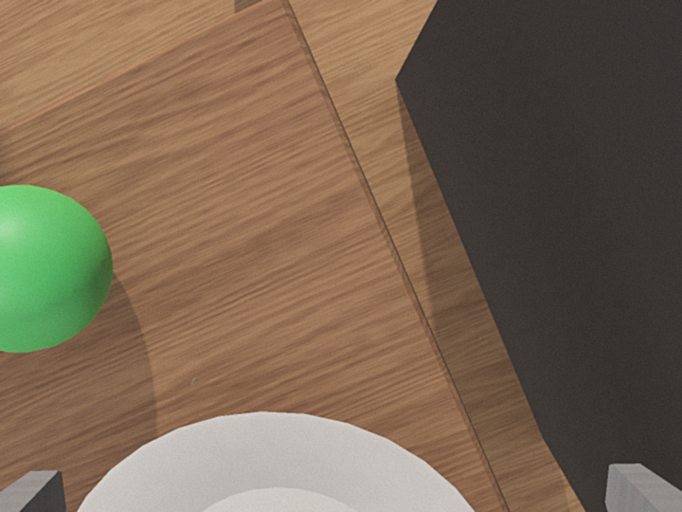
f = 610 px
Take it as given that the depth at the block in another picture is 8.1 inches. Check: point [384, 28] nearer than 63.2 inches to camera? yes
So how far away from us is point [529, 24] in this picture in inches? 10.8 inches
